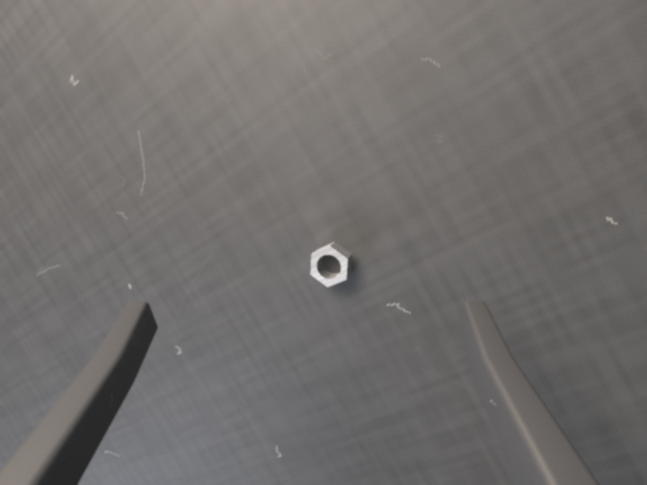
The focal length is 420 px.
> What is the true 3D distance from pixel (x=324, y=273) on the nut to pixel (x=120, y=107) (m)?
0.127 m
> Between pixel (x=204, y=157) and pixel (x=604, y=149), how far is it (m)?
That's roughly 0.161 m.
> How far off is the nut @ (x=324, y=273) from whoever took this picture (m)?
It's 0.186 m away.
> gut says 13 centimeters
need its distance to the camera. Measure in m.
Looks like 0.186 m.
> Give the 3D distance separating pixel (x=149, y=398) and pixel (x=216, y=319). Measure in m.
Around 0.072 m.
